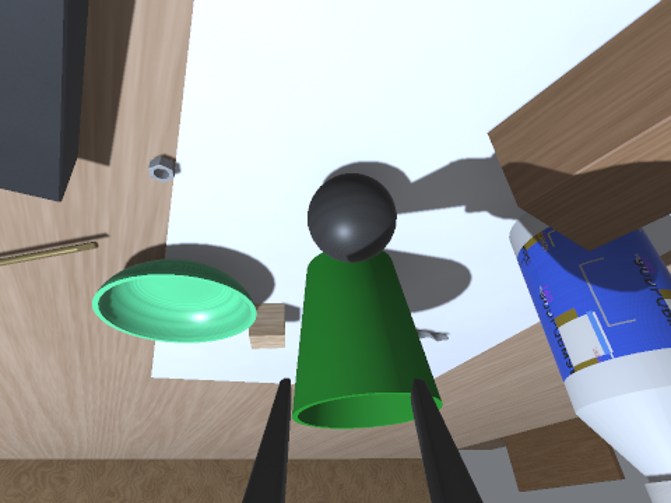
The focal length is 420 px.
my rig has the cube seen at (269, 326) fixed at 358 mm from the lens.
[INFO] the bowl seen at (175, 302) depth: 344 mm
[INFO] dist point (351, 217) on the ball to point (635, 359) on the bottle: 159 mm
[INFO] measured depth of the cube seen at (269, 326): 358 mm
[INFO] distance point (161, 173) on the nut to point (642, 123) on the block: 221 mm
